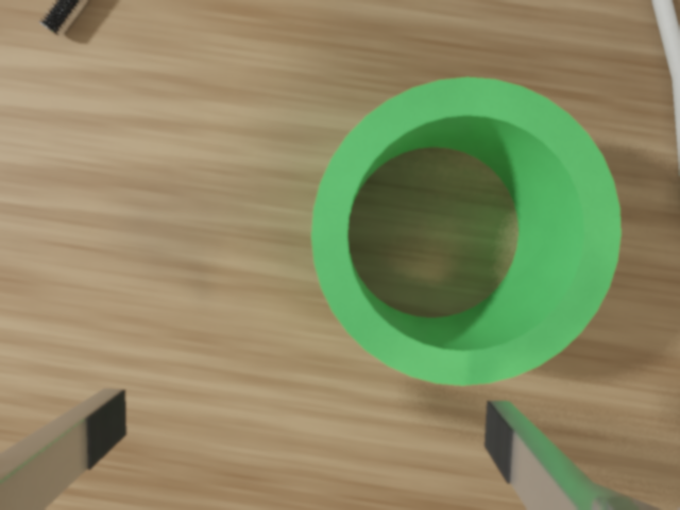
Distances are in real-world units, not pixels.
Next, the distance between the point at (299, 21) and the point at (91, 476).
22.9 centimeters.

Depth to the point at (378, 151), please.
12.4 centimeters.

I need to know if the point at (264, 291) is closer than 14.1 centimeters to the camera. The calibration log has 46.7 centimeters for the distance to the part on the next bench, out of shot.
No.

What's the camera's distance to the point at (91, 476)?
18.4 centimeters.

